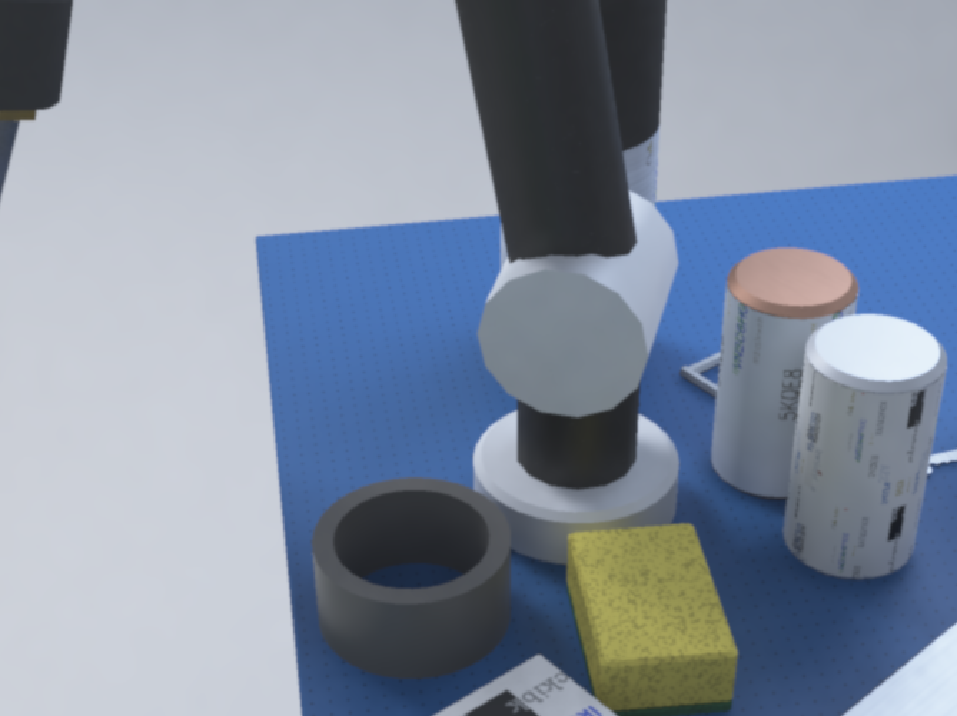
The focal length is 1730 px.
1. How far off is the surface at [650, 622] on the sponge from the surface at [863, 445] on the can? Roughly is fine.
13 cm
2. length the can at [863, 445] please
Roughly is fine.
13 cm
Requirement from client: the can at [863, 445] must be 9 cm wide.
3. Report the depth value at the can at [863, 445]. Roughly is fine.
82 cm
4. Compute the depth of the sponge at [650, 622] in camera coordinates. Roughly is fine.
80 cm
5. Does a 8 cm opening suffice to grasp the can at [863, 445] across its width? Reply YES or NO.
YES
